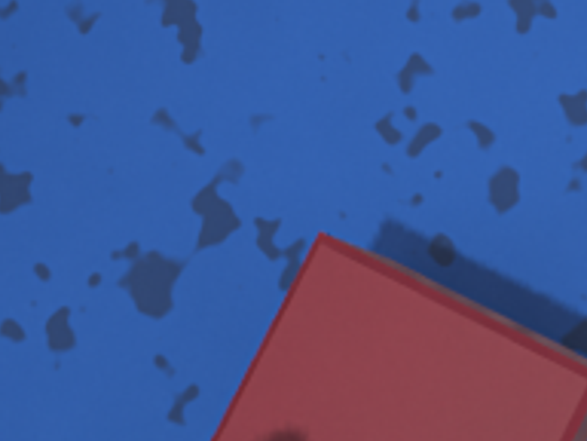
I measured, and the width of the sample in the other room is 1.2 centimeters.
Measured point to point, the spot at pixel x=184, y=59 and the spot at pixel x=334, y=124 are 3 centimeters apart.
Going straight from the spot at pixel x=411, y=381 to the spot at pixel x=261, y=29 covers 9 centimeters.
